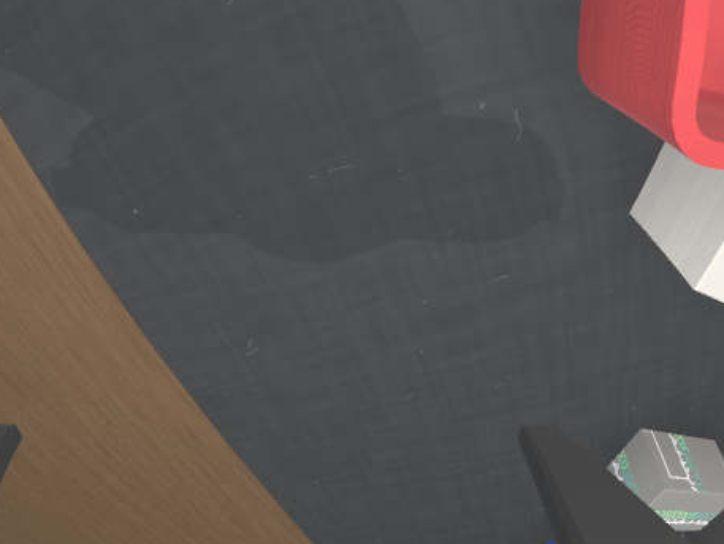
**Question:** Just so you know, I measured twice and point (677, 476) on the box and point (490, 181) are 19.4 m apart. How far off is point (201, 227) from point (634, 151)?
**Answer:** About 17 centimeters.

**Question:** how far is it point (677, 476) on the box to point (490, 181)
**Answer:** About 19.4 centimeters, going by the photo. Is 19.4 m a typo?

